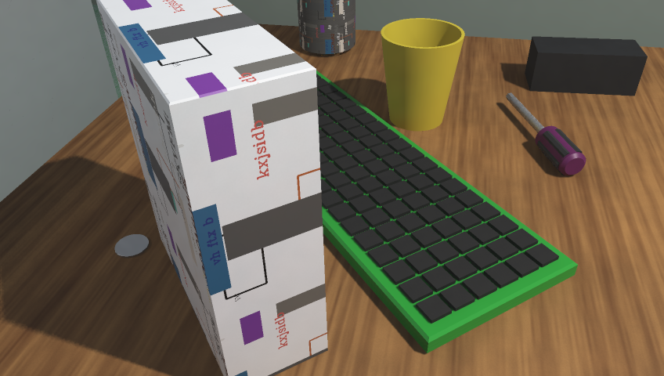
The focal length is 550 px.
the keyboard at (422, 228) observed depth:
41.2 centimeters
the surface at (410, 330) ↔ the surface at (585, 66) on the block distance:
40.1 centimeters
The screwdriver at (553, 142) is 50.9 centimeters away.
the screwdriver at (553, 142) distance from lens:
50.9 centimeters
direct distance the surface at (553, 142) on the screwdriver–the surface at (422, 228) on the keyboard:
17.4 centimeters
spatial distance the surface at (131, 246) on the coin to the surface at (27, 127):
46.9 centimeters
